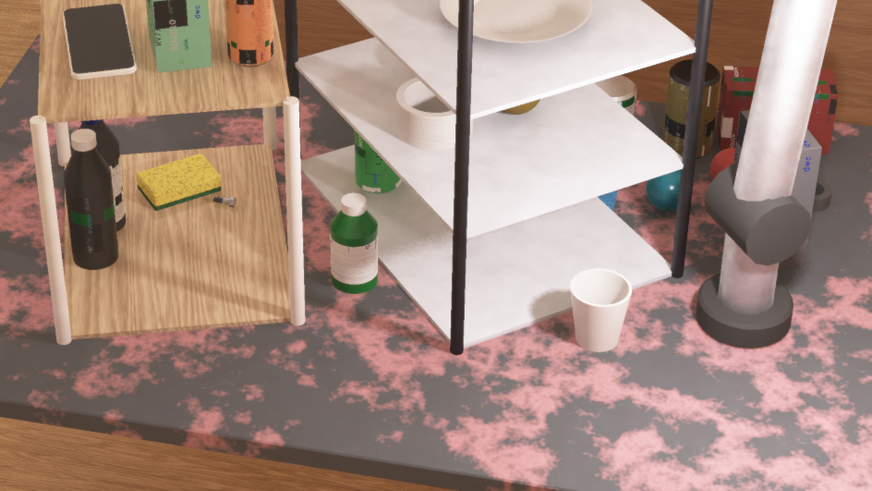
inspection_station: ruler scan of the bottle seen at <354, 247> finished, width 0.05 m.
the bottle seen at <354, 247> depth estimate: 2.05 m
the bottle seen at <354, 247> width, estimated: 0.05 m
